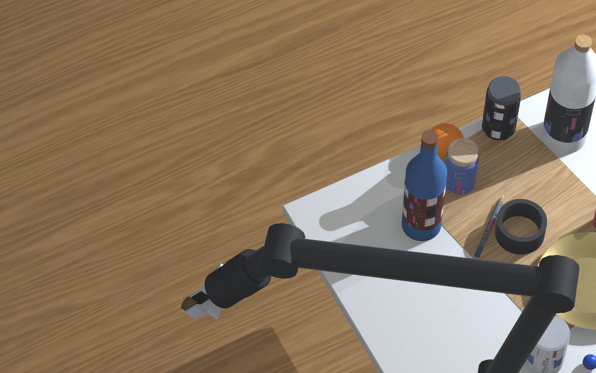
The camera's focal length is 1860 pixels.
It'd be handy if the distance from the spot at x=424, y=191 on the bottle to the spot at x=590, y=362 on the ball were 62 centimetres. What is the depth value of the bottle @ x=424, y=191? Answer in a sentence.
The camera is 339 centimetres from the bottle @ x=424, y=191.
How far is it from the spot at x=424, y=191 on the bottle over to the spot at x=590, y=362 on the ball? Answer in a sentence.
I'd say 43 centimetres.
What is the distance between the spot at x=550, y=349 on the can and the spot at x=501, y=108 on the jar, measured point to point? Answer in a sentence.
I get 52 centimetres.
